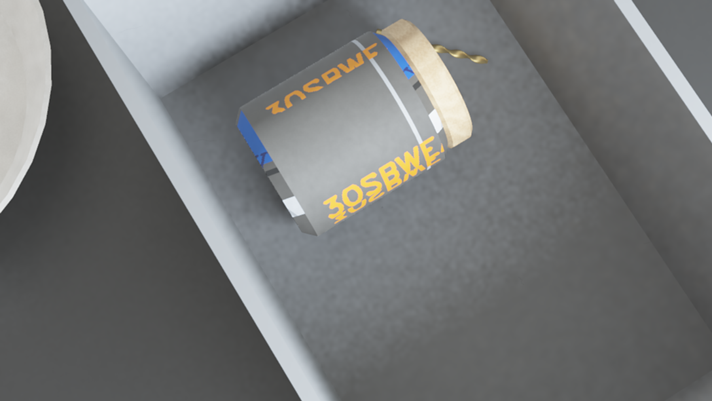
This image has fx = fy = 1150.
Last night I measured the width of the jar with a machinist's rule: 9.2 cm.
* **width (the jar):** 9.2 cm.
